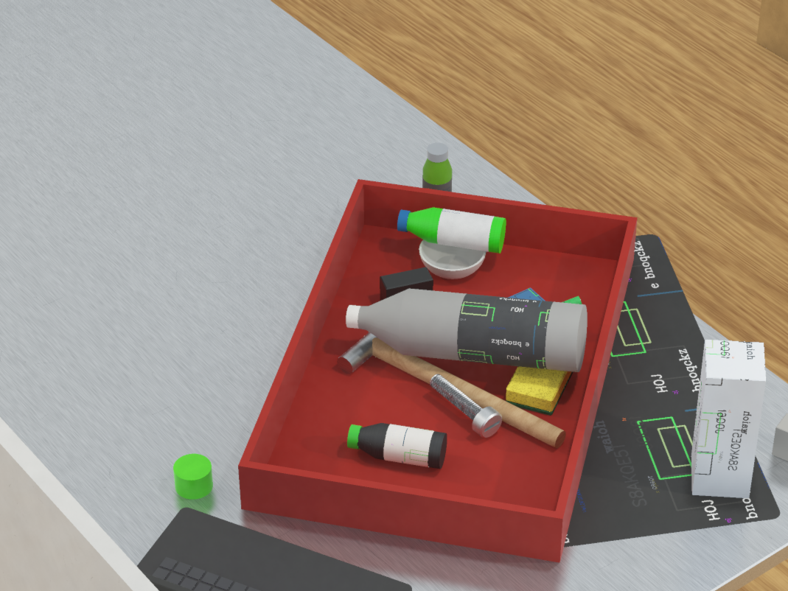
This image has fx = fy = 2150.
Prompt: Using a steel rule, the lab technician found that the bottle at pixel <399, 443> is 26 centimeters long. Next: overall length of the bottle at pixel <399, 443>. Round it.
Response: 26 centimeters

